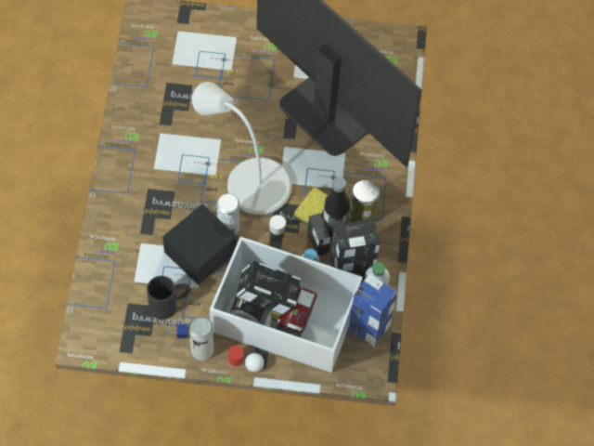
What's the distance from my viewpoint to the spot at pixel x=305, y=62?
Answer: roughly 3.95 m
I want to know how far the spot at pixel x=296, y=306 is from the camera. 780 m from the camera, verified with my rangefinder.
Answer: 780 m can't be right. It looks like about 3.65 m.
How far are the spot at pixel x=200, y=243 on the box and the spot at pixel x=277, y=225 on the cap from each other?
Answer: roughly 0.21 m
